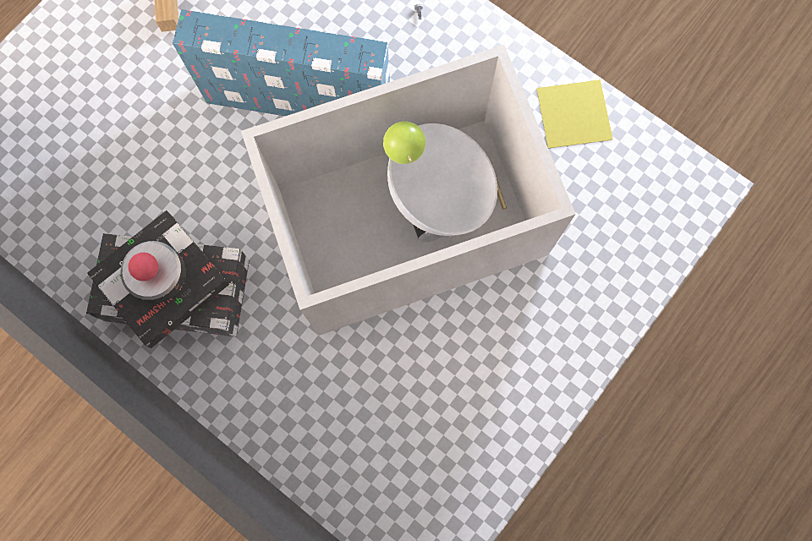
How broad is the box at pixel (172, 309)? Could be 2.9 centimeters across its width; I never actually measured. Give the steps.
Distance ≈ 116.2 cm
Edges: (117, 311), (198, 247)
Span in the image = √((198 - 117)² + (311 - 247)²) = 103 px
Focal length ≈ 810 px
Actual span = distance × span in the image / focal length = 116.2 × 103 / 810 = 14.8 cm
